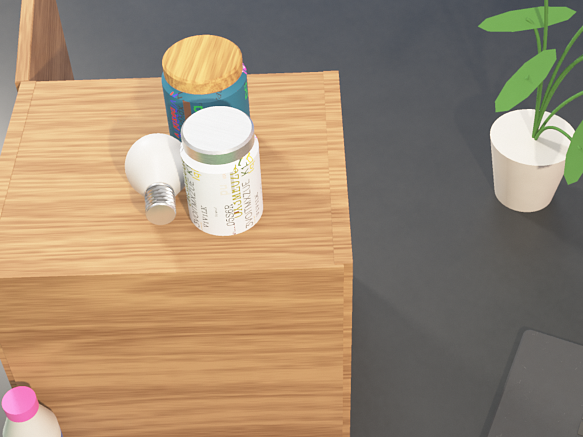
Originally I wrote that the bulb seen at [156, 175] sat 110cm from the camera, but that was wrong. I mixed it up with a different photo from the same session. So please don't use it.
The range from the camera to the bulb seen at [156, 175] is 84.3cm.
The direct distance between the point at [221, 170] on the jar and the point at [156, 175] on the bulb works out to 7.5cm.
